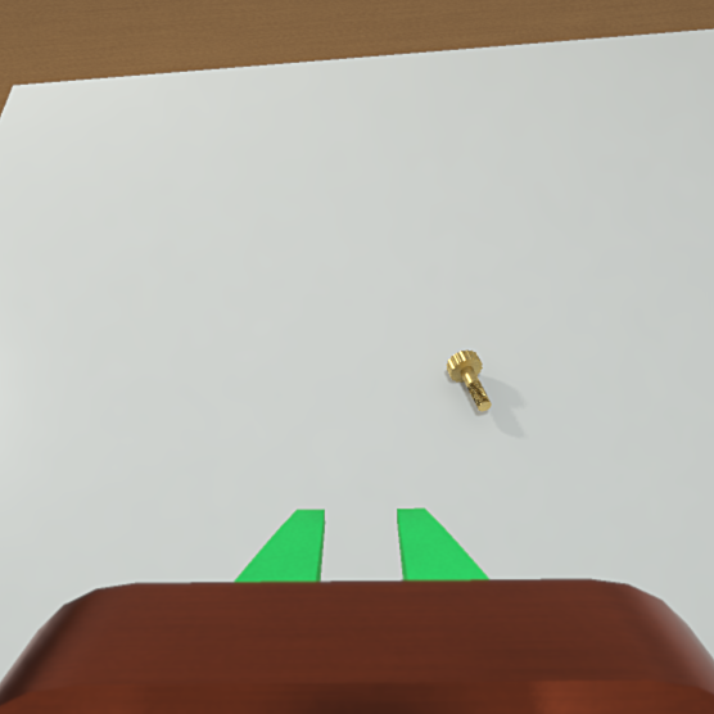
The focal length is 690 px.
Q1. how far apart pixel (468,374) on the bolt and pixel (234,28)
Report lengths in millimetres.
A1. 2526 millimetres

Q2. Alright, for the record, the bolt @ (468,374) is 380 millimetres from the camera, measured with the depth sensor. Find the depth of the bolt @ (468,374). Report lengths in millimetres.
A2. 380 millimetres

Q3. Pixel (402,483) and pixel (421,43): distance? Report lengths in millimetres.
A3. 2396 millimetres

